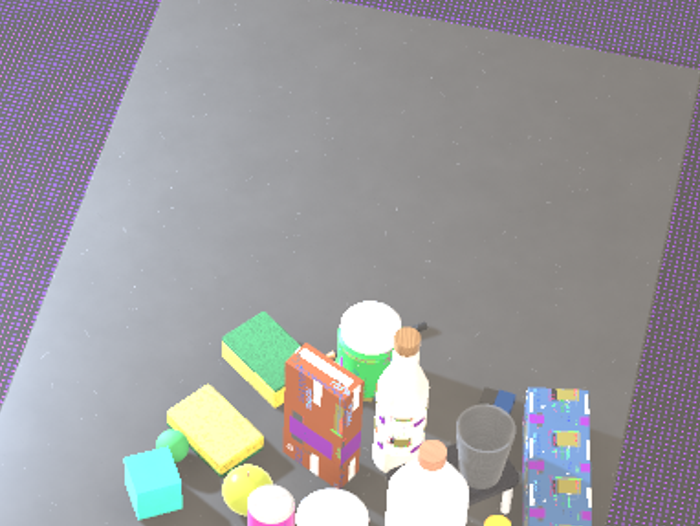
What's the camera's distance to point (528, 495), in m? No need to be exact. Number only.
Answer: 3.1
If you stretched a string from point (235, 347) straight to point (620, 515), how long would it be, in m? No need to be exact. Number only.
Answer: 0.9
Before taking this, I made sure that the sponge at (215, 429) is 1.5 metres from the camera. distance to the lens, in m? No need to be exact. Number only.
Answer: 1.5
